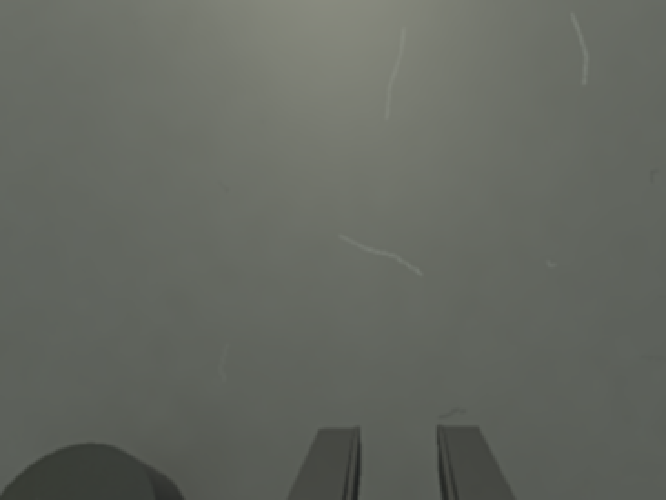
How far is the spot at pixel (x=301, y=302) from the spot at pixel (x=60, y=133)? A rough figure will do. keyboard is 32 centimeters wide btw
About 11 centimeters
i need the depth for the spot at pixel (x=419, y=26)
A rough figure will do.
About 22 centimeters
